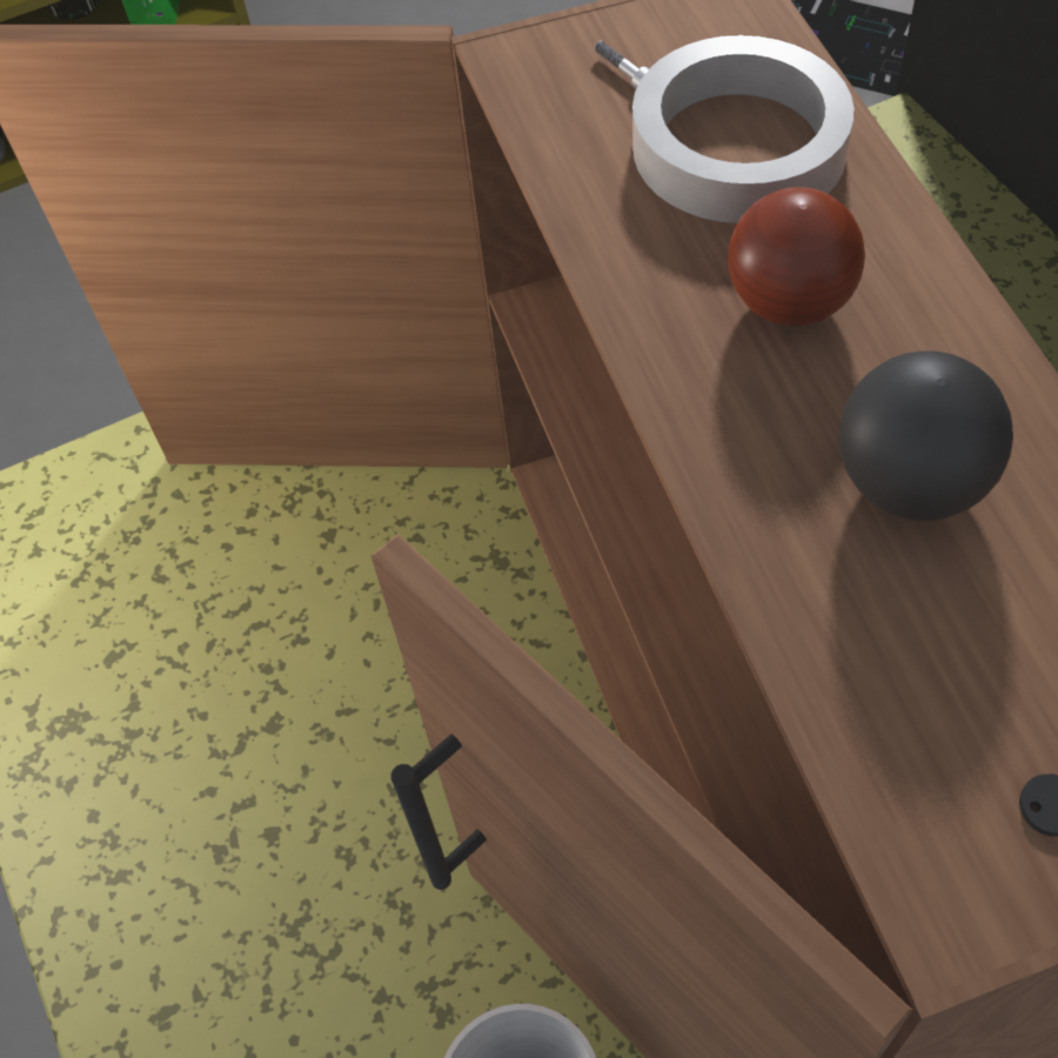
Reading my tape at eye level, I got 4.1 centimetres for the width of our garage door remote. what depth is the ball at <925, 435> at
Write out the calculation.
True size ~ 6.2 cm
Edge pixels: (865, 496), (987, 373)
Size in pixels = sqrt((987 - 865)**2 + (496 - 373)**2) = 173 px
Focal length ~ 1350 px
Depth = focal length * true size / size in pixels = 1350 * 6.2 / 173 = 48.4 cm
